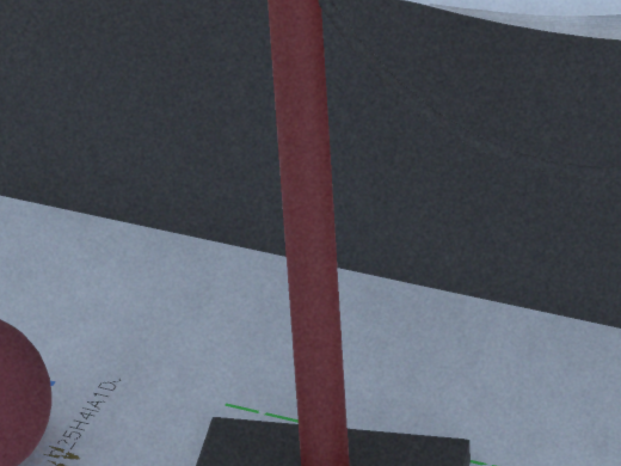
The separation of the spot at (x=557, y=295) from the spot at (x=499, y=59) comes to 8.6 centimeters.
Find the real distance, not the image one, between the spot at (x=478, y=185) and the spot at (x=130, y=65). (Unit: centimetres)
~11.7 centimeters

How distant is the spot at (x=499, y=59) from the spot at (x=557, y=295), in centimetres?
8.6 centimeters

